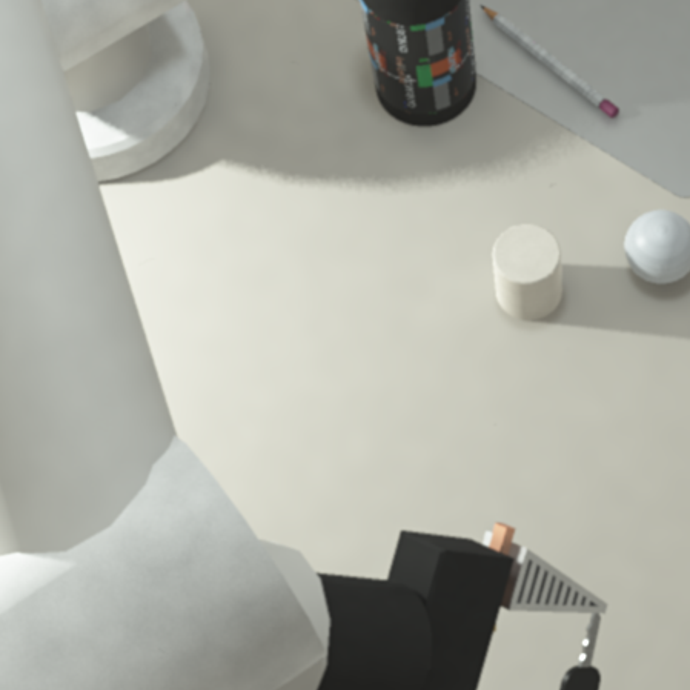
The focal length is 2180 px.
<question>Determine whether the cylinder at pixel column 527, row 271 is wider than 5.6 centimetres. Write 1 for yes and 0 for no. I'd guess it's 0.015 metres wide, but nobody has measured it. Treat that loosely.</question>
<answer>0.</answer>
